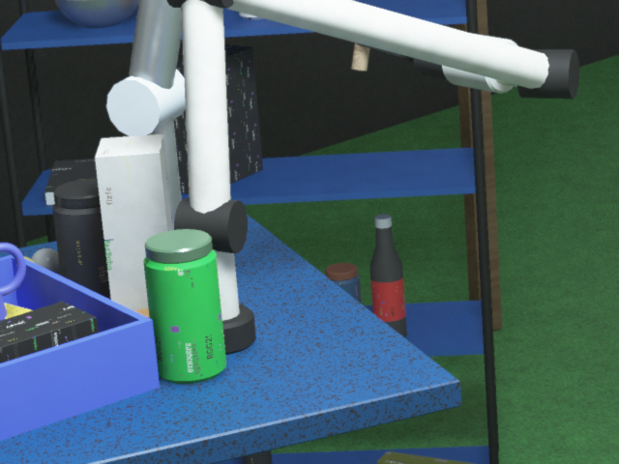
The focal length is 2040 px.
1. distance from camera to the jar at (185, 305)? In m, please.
2.08 meters.
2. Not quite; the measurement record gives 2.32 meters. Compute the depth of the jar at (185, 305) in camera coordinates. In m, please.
2.32 meters.
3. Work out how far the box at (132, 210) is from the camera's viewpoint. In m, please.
2.51 meters.
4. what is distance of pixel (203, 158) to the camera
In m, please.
2.38 meters.
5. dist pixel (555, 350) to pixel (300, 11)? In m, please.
2.67 meters.
